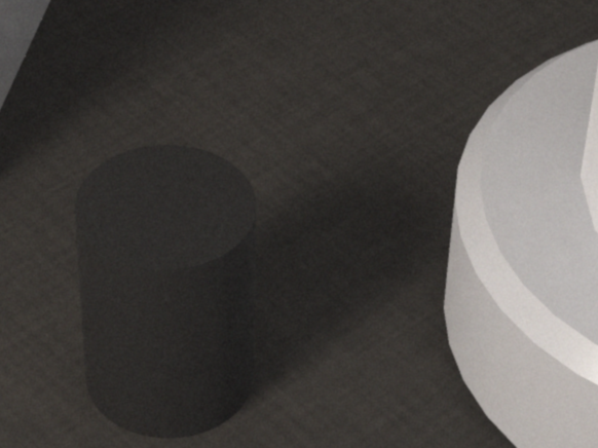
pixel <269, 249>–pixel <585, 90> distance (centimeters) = 6.7
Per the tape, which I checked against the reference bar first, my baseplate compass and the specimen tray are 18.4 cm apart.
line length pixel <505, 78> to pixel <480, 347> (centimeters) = 9.5
